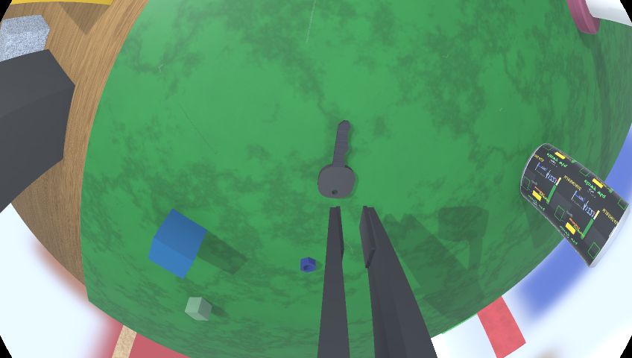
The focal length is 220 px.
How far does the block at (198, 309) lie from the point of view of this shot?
~20.3 cm

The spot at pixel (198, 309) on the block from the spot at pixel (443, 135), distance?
~30.1 cm

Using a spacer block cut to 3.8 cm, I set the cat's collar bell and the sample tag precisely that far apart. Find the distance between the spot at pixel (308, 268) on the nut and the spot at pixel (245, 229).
~6.6 cm

